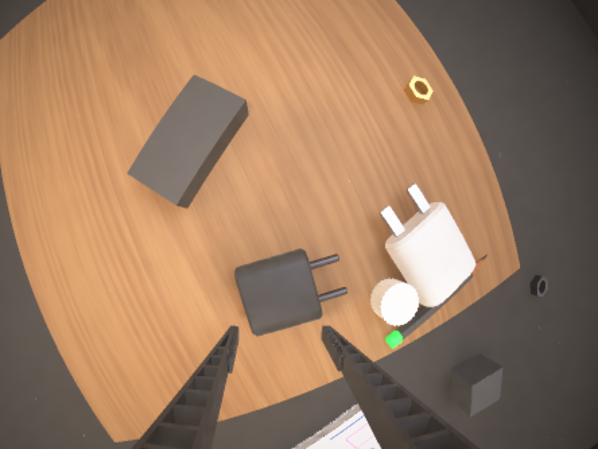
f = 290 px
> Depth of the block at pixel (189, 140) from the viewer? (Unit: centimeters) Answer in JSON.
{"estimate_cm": 13.7}
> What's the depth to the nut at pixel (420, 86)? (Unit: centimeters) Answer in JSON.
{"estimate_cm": 17.2}
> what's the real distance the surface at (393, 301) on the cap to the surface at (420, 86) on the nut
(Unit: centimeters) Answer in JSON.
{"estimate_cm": 14.1}
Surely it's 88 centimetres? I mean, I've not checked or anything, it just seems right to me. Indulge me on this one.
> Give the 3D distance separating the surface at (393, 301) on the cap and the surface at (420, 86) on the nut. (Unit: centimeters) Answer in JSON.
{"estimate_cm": 14.1}
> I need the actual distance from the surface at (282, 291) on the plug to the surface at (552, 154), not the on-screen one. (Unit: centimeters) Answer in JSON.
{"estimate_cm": 27.4}
